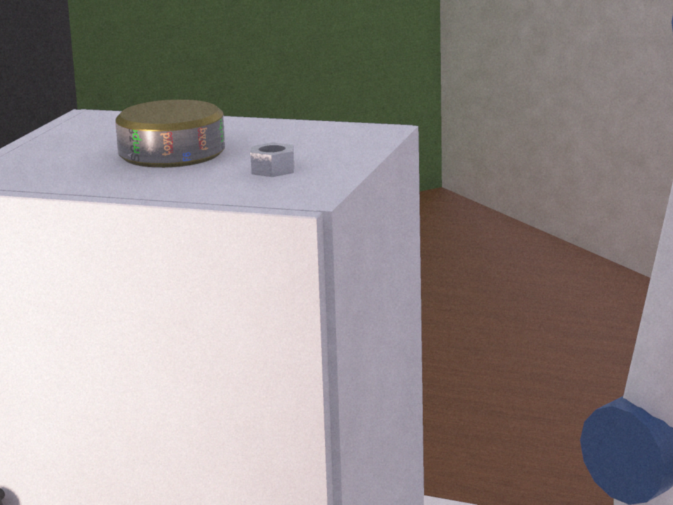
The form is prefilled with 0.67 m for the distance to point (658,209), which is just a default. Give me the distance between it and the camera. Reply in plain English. The range from the camera to point (658,209) is 4.602 m.
